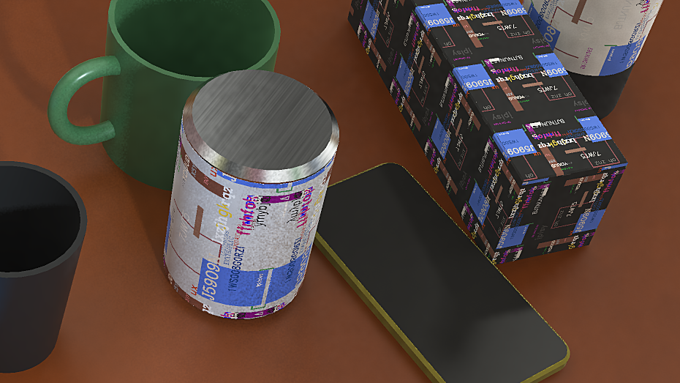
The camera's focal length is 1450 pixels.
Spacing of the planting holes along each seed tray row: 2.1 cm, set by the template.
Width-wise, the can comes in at 7.2 cm.
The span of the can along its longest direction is 12.6 cm.
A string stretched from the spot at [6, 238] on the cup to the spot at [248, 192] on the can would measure 12.3 cm.
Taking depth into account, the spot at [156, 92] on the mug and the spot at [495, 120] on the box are 17.8 cm apart.
